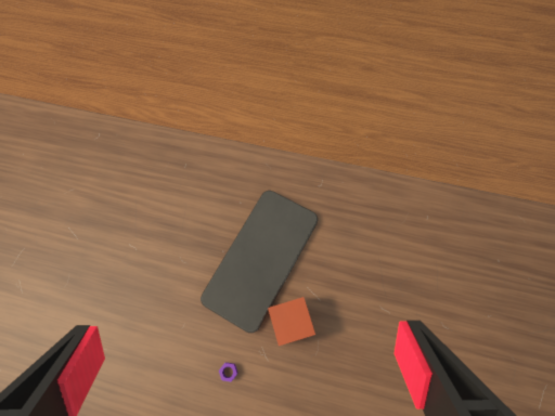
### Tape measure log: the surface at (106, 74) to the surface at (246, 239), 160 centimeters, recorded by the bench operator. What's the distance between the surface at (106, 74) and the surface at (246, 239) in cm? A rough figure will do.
160 centimeters

